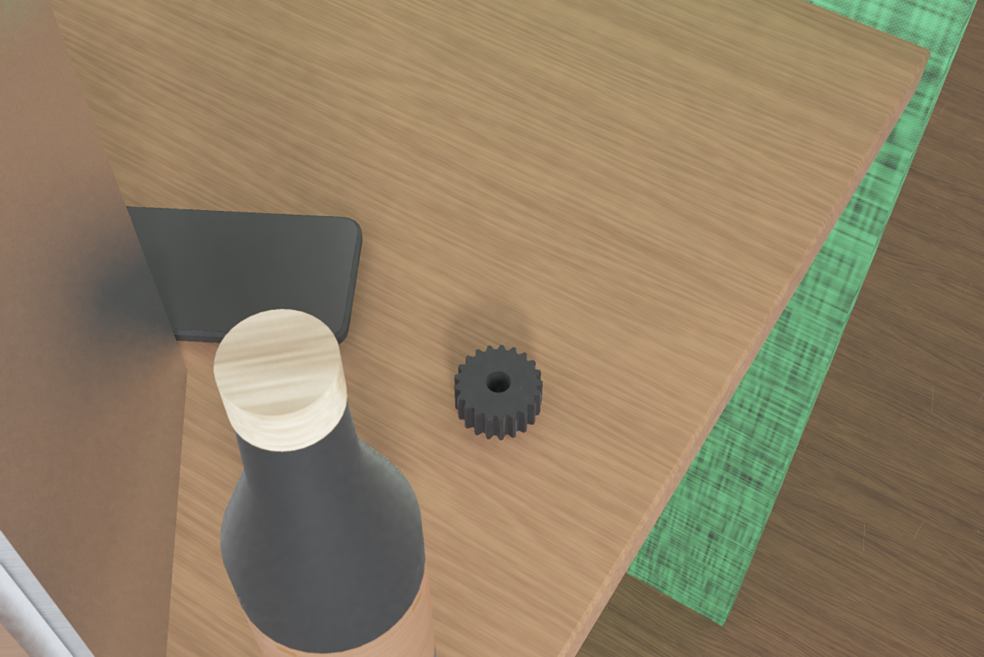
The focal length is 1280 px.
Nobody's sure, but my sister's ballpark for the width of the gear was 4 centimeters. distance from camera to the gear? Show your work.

Actual size ≈ 3.7 cm
Edge pixels: (454, 392), (541, 392)
Apparent size = 541 - 454 = 87 px
Depth = focal length * actual size / apparent size = 1280 * 3.7 / 87 = 54.4 cm
